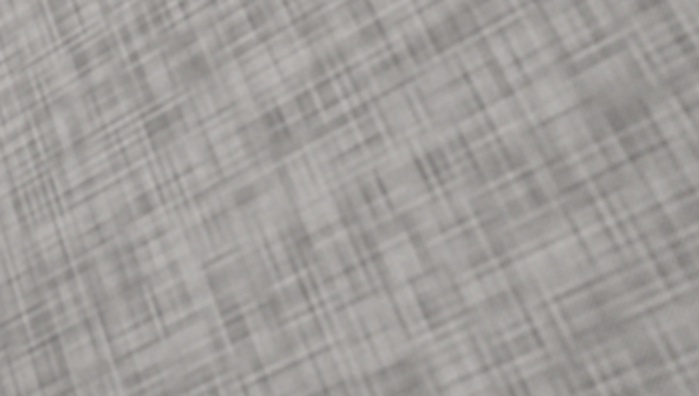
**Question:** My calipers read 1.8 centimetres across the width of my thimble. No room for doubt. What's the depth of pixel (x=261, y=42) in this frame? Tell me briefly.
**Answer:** 20.9 centimetres.

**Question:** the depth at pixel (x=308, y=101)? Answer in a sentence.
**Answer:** Its depth is about 20.4 centimetres.

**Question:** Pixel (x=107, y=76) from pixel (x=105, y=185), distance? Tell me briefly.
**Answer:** Straight line: 2.4 centimetres.

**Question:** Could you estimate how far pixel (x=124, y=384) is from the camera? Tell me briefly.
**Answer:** Somewhere near 20.6 centimetres.

